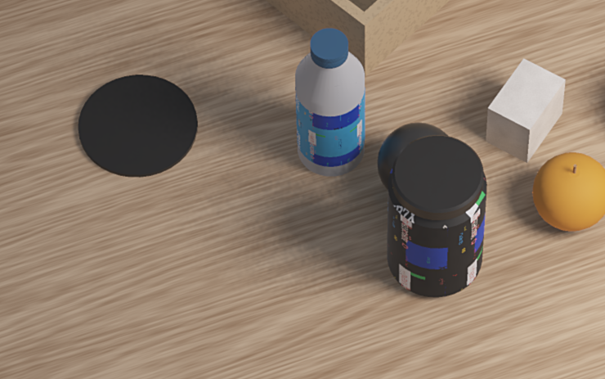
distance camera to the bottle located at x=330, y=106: 7.8 feet.
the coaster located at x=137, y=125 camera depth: 8.2 feet.
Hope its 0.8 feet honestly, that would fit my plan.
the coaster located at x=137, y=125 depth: 8.2 feet.
